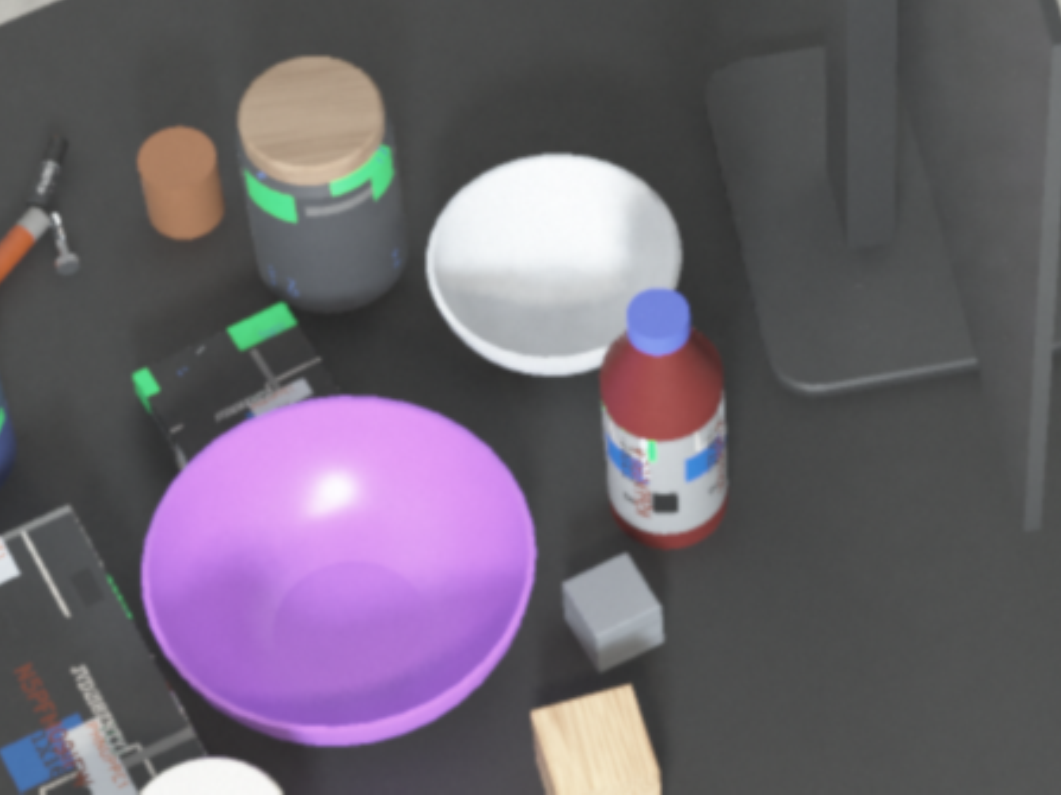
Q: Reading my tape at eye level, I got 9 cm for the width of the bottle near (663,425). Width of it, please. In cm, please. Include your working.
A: Actual size ≈ 9.0 cm, as given
No estimate is needed, so the answer is 9.0 cm.
